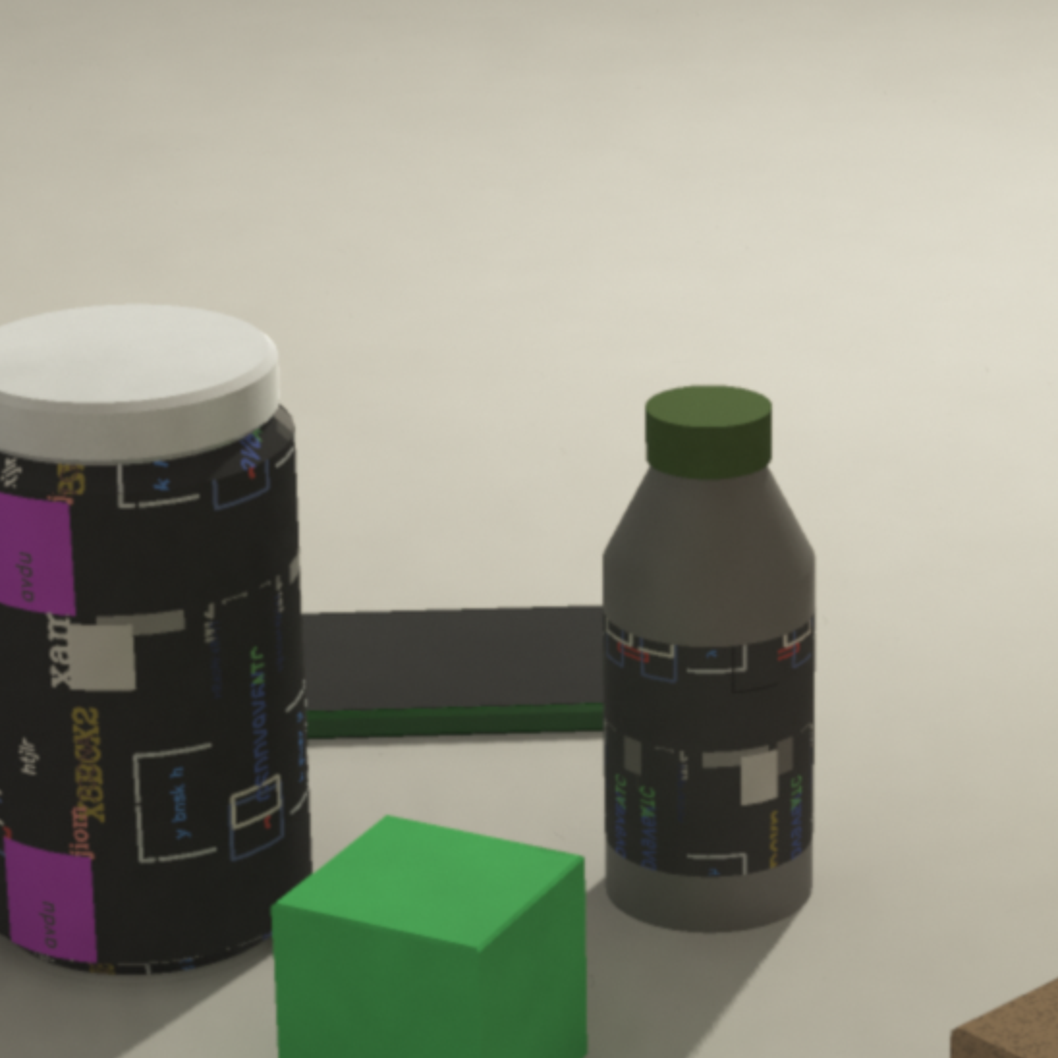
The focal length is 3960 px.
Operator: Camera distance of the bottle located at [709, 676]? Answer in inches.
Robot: 36.6 in
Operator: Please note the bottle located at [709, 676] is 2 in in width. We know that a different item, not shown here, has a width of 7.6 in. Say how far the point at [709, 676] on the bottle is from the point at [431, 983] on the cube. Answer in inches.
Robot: 4.9 in
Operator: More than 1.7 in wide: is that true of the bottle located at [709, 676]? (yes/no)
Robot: yes
